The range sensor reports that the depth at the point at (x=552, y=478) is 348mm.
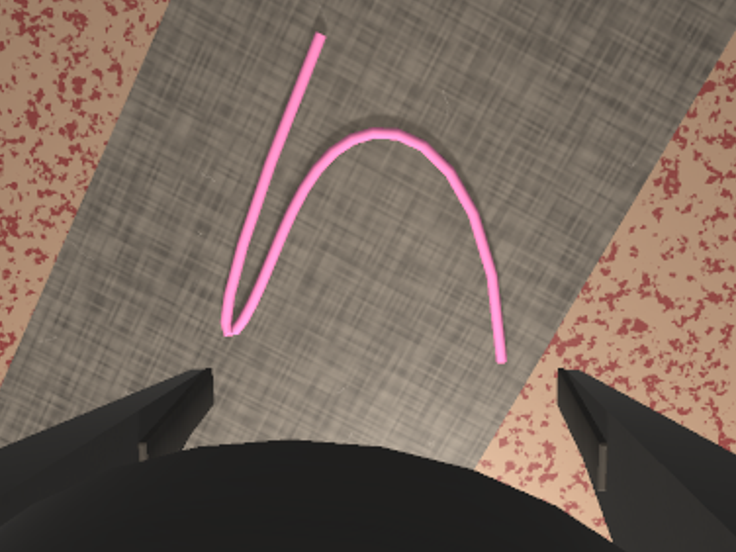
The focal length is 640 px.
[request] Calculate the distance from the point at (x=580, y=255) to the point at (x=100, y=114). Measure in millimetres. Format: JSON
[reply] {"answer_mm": 250}
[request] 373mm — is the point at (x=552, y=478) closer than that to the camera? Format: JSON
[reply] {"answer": true}
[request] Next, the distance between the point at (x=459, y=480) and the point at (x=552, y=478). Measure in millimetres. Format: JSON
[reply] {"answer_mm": 336}
